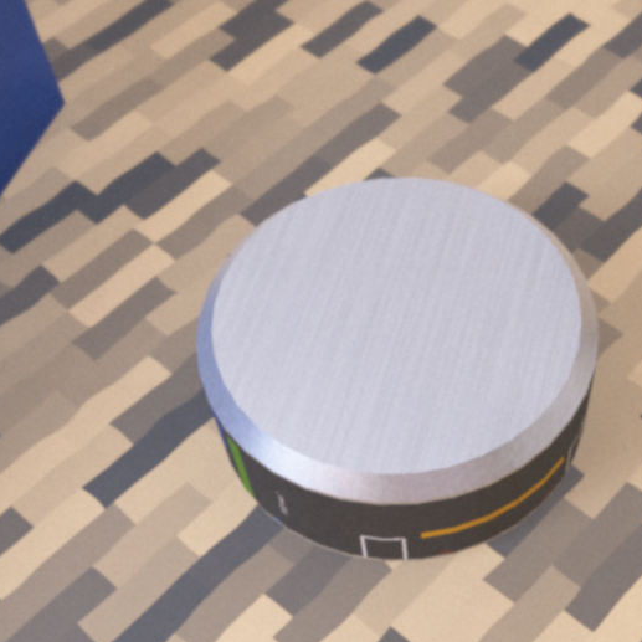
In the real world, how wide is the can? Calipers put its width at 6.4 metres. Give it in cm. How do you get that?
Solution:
6.4 metres can't be right, so I'll go by the picture.
Depth ≈ 22.7 cm
Endpoints: (219, 428), (593, 303)
Size in pixels = √((593 − 219)² + (428 − 303)²) = 394 px
Focal length ≈ 1100 px
True size = depth × size in pixels / focal length = 22.7 × 394 / 1100 = 8.1 cm
